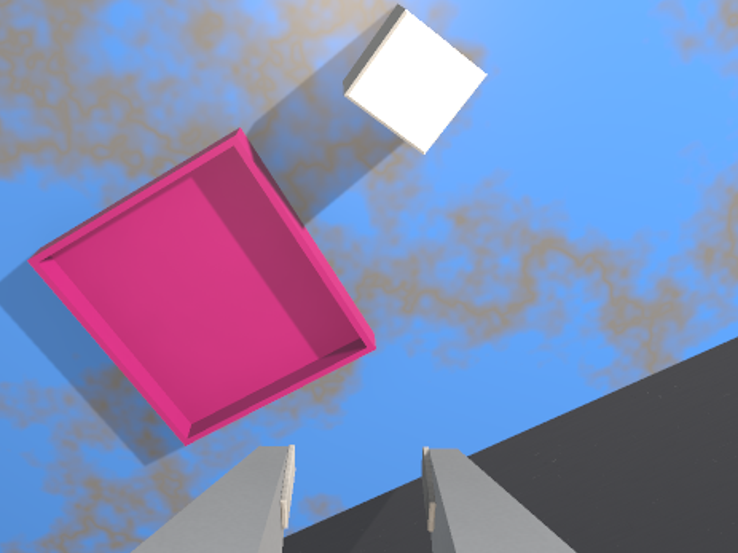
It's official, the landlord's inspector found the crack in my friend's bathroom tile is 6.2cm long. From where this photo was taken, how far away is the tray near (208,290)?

36.1cm.

